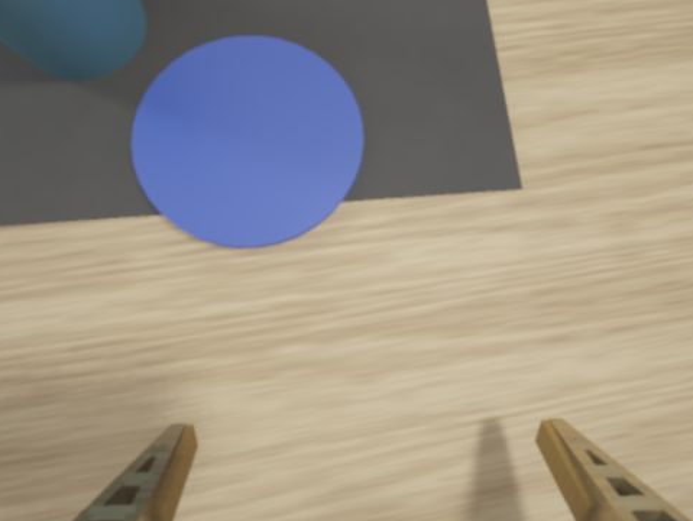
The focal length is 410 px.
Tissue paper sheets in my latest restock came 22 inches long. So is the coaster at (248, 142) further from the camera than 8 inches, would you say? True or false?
false
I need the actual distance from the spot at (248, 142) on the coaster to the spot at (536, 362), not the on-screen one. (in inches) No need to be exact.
5 inches
